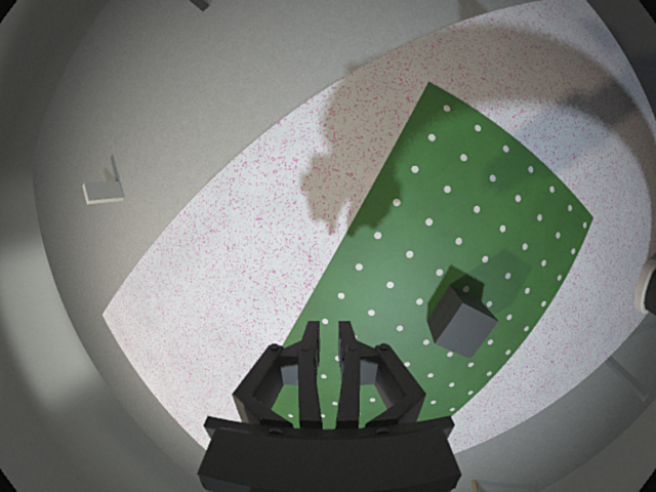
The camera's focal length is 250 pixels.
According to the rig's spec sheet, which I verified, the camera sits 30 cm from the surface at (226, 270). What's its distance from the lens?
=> 30 cm.
